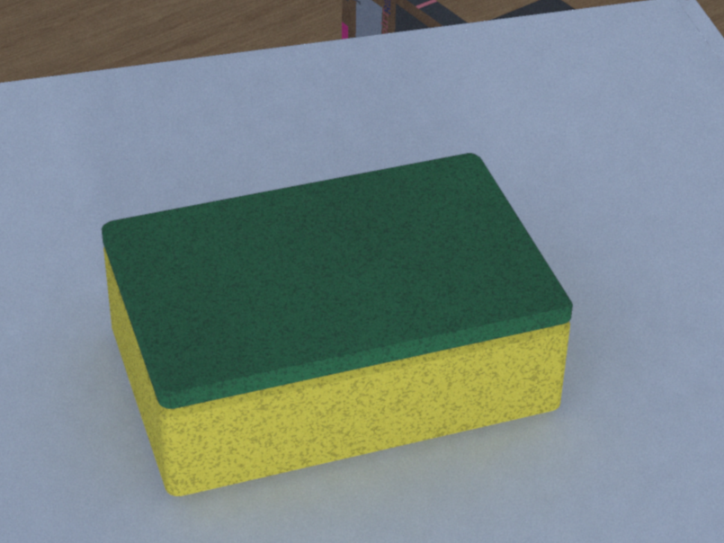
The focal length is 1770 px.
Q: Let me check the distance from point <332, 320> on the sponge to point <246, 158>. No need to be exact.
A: It comes to 5 inches.
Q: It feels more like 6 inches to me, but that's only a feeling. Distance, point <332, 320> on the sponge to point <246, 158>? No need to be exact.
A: 5 inches
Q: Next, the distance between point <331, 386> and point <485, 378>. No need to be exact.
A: My estimate is 2 inches.
